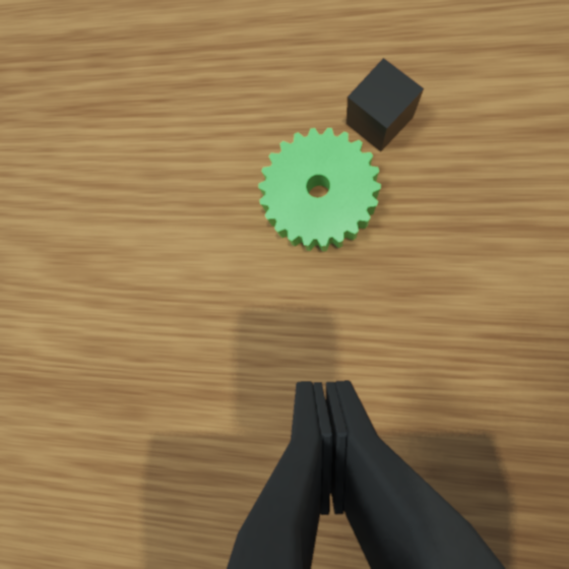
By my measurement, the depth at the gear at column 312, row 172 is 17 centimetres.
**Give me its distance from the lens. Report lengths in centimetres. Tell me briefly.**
17cm.

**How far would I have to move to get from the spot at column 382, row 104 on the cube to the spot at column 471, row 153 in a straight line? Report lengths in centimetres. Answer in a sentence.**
I get 5.2cm.

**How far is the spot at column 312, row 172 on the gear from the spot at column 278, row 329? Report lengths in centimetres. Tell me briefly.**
7.7cm

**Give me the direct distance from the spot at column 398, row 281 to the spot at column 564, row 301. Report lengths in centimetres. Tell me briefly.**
Straight line: 7.2cm.

